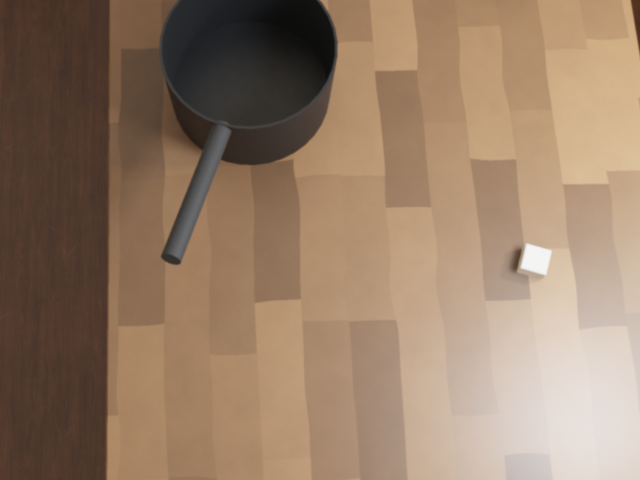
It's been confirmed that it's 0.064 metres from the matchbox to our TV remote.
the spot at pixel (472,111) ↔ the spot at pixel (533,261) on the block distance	0.204 metres
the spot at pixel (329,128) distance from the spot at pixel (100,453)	1.046 metres
